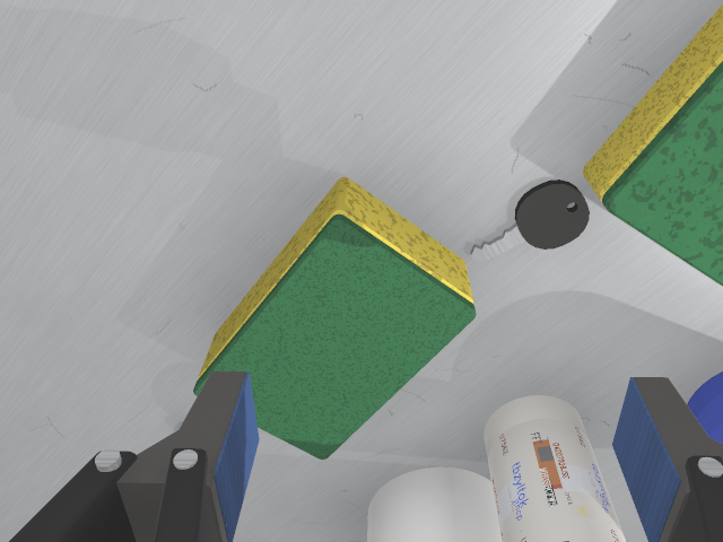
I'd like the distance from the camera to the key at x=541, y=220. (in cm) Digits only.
23.2
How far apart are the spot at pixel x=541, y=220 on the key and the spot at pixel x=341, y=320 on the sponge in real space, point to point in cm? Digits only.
8.5
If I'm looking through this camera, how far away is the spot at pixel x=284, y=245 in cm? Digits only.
24.6
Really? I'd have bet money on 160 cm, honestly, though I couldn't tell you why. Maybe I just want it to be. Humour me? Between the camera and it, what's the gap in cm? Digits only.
24.6
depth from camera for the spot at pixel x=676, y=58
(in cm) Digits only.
20.3
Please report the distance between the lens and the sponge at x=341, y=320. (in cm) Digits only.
21.8
